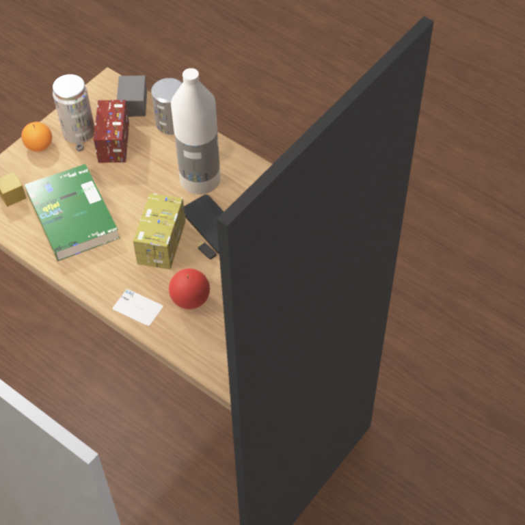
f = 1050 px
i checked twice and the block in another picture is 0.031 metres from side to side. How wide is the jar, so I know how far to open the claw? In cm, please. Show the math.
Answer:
Depth ≈ 225.4 cm
Opposite edges: (58, 112), (89, 105)
Span in the image = sqrt((89 - 58)^2 + (112 - 105)^2) = 32 px
Real span = depth * span in the image / focal length = 225.4 * 32 / 1050 = 6.9 cm
